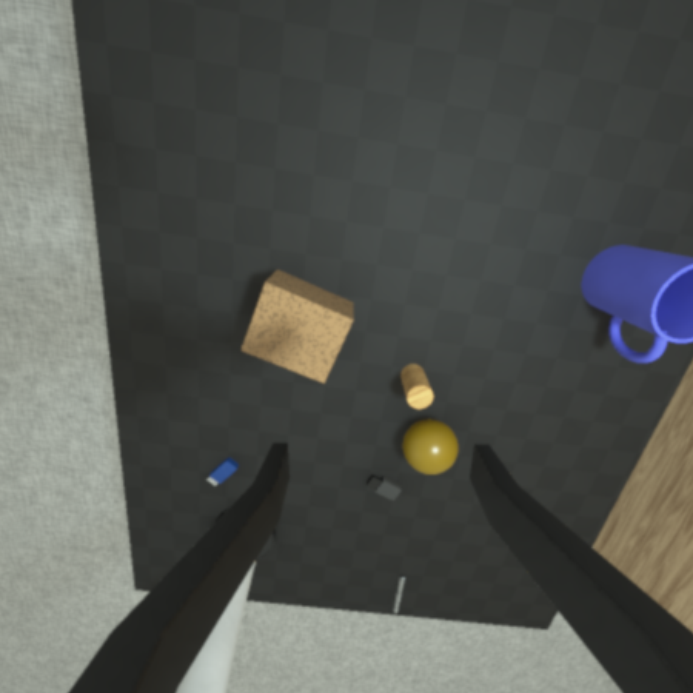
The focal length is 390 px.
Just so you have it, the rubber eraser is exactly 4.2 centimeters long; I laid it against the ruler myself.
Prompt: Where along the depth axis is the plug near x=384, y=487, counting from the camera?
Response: 52.5 centimeters

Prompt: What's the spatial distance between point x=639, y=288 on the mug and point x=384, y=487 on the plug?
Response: 36.6 centimeters

